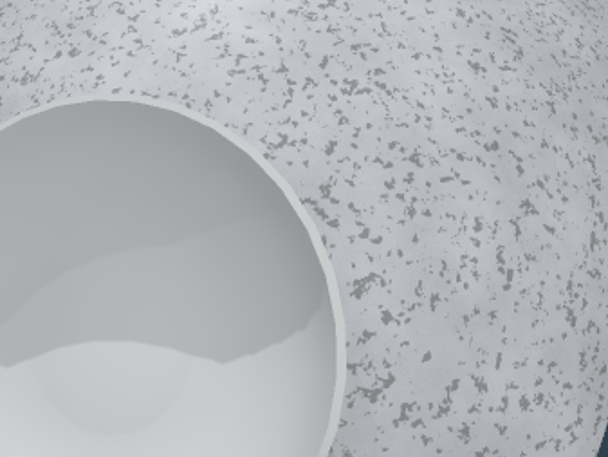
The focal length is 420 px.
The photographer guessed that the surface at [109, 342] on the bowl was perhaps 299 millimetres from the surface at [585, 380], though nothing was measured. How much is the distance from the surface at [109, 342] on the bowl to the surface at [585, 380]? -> 235 millimetres or so.
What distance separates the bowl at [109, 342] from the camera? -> It's about 156 millimetres away.
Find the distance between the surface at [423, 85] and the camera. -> I'd say 207 millimetres.
